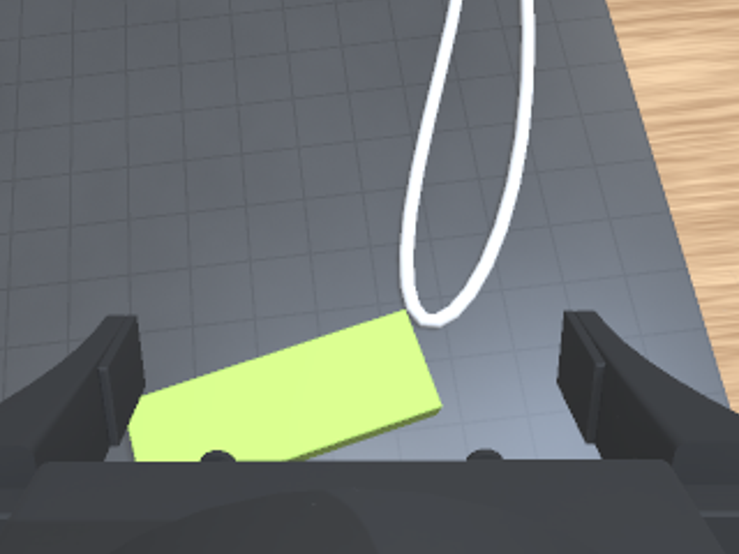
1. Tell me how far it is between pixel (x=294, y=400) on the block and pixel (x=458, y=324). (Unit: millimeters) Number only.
74
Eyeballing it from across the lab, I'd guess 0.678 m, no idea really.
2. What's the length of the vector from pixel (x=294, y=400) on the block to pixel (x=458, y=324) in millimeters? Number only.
74
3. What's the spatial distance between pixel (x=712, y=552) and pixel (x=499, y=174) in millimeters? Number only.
257
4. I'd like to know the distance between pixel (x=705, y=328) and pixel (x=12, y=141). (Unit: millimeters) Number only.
301
